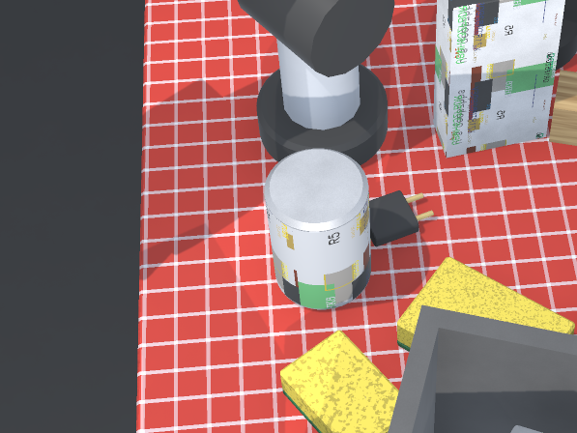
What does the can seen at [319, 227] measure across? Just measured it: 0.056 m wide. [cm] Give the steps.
Physical size = 5.6 cm (from the question)
Answer: 5.6 cm
